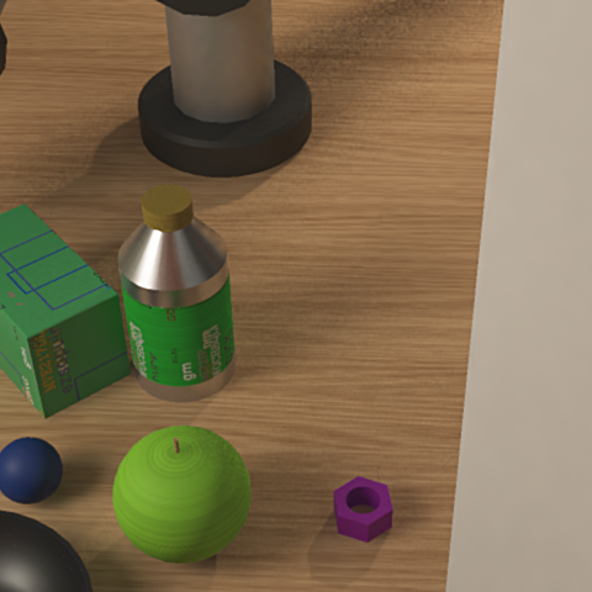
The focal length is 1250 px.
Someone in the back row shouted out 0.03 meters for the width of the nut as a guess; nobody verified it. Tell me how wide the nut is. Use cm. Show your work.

Depth ~ 72.5 cm
Opposite edges: (334, 509), (391, 509)
Span in the image = 391 - 334 = 57 px
Physical span = depth * span in the image / focal length = 72.5 * 57 / 1250 = 3.3 cm
